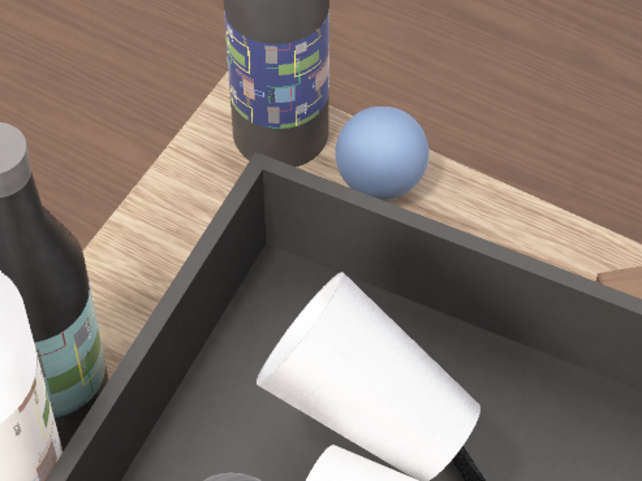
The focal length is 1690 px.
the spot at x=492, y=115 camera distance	227 cm.
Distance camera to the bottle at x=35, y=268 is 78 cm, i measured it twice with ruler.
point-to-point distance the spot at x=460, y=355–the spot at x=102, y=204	125 cm.
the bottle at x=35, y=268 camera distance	78 cm.
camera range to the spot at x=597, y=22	231 cm.
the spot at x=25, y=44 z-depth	229 cm.
